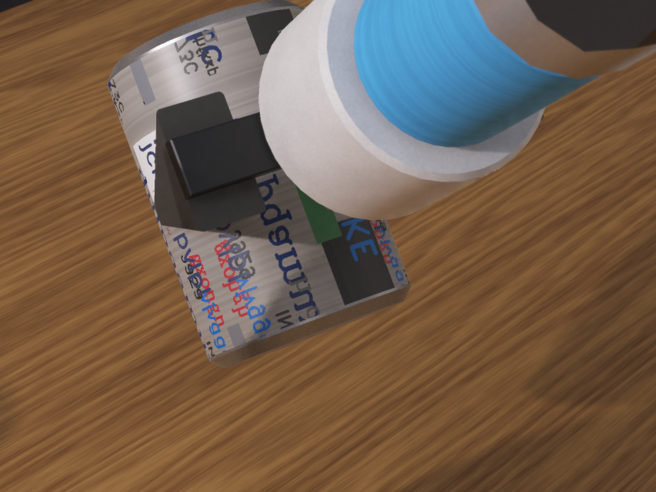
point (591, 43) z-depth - 0.32 m
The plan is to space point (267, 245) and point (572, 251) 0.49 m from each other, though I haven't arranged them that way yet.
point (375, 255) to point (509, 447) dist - 0.16 m
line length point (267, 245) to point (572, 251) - 0.31 m
